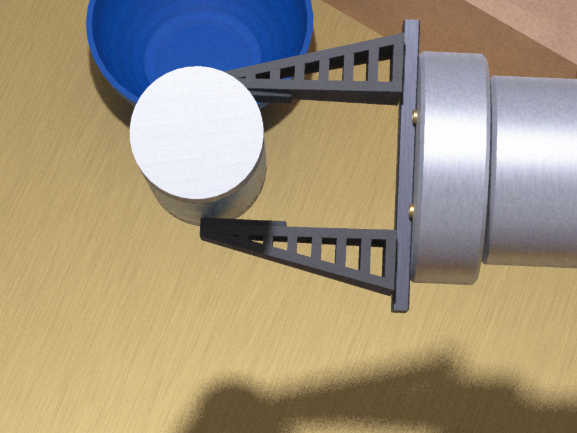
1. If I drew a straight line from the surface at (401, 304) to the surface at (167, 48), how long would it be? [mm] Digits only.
423
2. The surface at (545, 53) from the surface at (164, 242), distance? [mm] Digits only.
212
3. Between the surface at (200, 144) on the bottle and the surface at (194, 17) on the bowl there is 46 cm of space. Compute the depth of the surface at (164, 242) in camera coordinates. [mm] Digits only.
1186
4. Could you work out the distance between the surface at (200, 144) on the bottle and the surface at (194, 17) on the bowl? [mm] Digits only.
460
